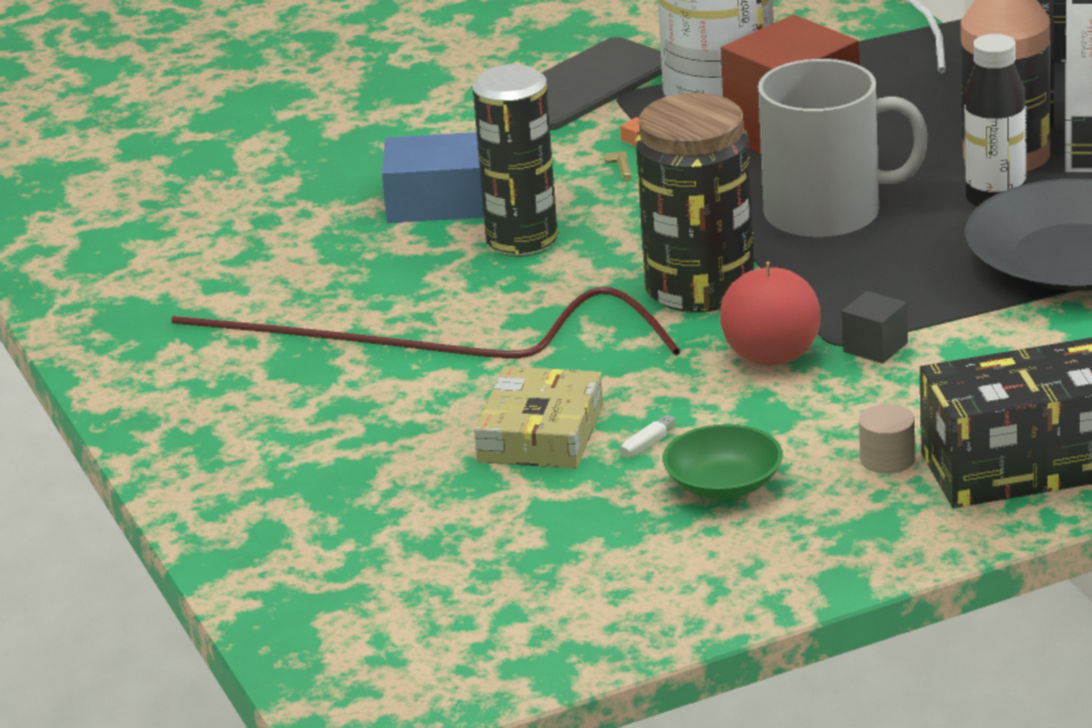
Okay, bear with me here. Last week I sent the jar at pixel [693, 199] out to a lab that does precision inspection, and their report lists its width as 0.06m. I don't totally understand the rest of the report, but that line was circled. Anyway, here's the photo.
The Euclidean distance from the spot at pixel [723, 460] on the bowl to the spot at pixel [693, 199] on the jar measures 0.17m.
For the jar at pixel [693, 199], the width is 0.06m.
